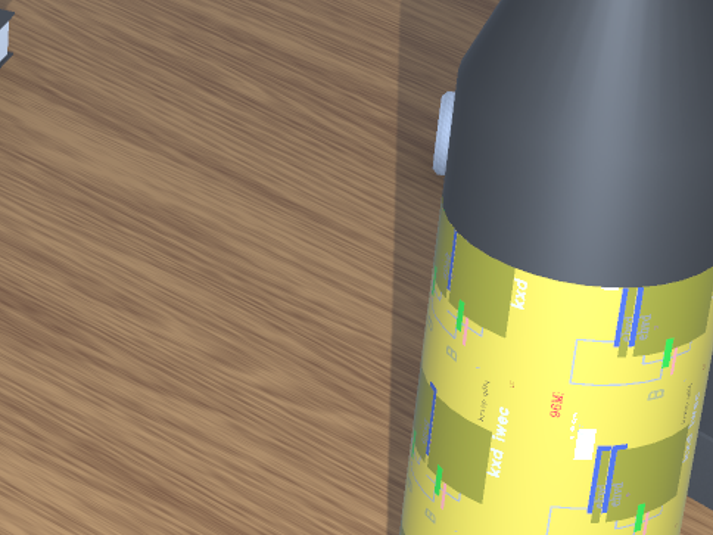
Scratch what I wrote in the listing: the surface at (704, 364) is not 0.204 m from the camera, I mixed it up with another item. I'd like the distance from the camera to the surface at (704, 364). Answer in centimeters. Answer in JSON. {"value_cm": 78.5}
